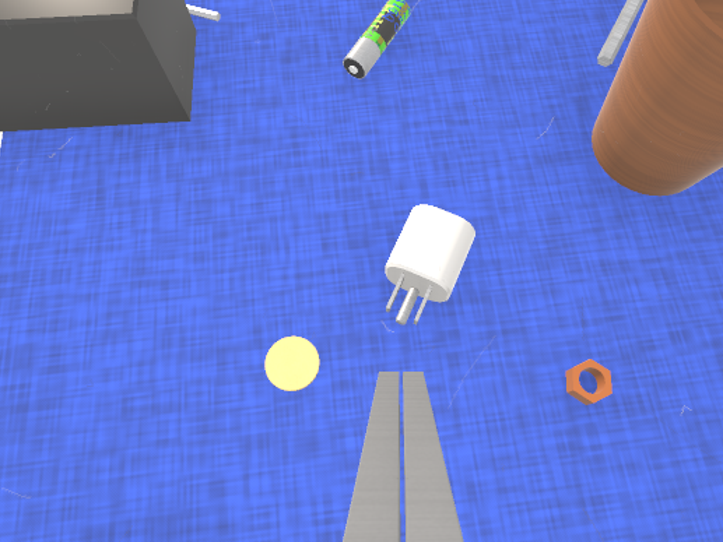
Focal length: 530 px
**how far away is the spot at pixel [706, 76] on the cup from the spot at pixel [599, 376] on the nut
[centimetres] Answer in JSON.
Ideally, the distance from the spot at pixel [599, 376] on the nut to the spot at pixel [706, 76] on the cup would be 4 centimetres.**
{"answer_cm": 12}

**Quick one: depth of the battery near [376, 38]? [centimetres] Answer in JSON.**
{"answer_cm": 28}

